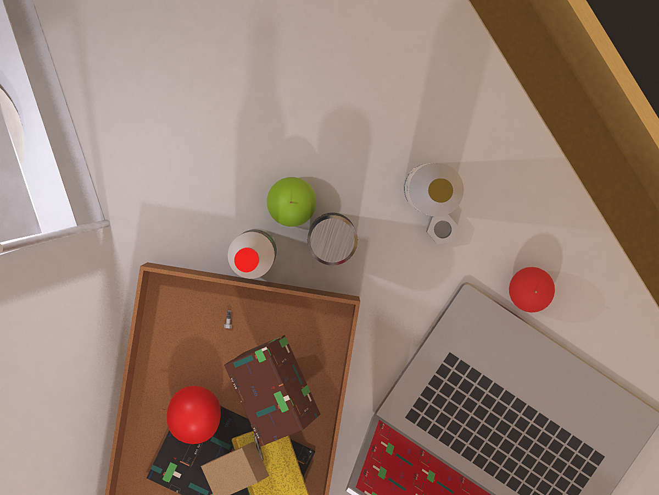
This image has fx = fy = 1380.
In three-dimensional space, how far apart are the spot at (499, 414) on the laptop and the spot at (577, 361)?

It comes to 0.13 m.

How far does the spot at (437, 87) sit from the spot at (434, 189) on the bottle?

They're about 0.26 m apart.

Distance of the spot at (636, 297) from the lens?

Estimated at 1.93 m.

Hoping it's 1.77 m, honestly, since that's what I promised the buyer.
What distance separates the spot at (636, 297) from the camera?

1.93 m, roughly.

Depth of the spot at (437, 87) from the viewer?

Depth: 1.91 m.

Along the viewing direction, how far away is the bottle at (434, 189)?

Close to 1.7 m.

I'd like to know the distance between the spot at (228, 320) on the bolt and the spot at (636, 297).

I get 0.57 m.

